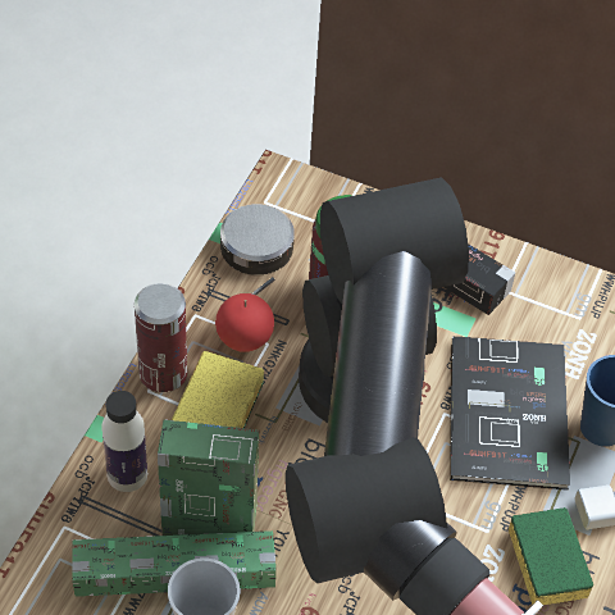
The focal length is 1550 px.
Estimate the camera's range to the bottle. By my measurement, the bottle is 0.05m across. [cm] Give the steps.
True size = 5.0 cm, as given
Edge pixels: (104, 442), (143, 439)
Size in the image = √((143 − 104)² + (442 − 439)²) = 39 px
Depth = focal length × true size ÷ size in the image = 1550 × 5.0 ÷ 39 = 198.7 cm
